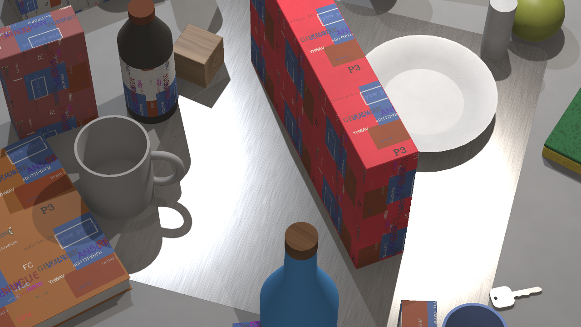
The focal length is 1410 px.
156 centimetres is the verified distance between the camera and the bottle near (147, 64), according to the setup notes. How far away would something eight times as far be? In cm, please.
1248
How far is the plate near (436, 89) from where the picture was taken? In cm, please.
168
